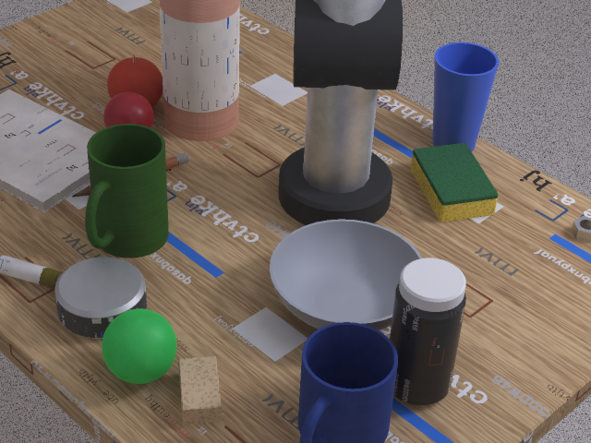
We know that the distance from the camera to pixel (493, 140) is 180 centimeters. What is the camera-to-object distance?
180 centimeters
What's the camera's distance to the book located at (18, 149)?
92.7 centimeters
